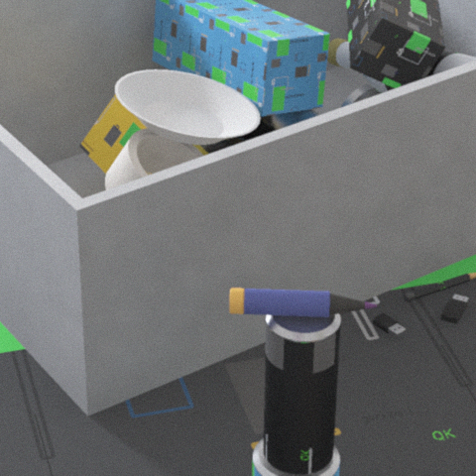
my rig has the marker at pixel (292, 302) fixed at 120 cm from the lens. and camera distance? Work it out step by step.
Depth ≈ 120.0 cm, as given
No estimate is needed, so the answer is 120.0 cm.
